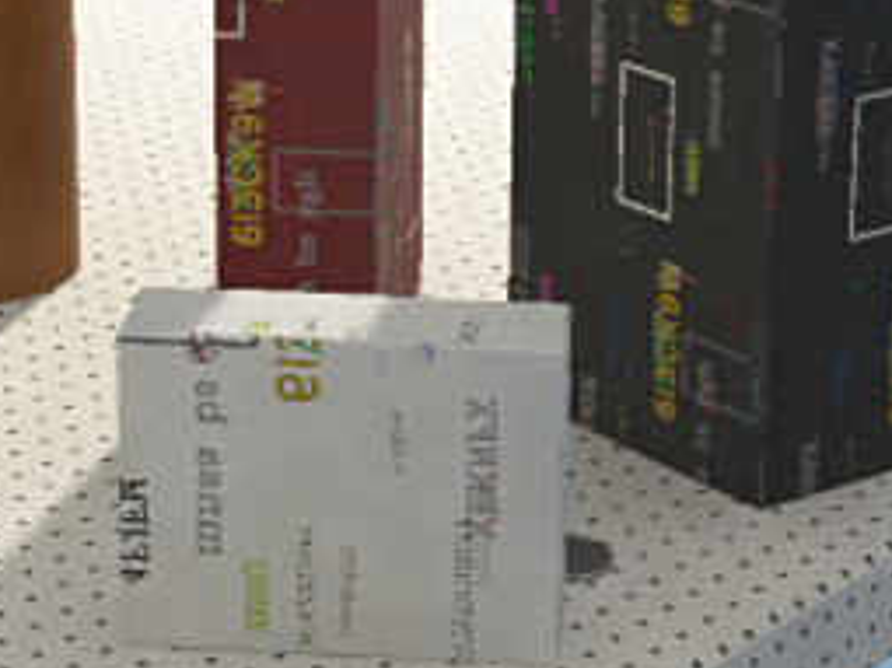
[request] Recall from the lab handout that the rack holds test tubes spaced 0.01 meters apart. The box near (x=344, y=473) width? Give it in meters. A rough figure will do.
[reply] 0.09 meters.
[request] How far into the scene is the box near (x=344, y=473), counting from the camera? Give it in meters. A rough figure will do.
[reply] 0.77 meters.
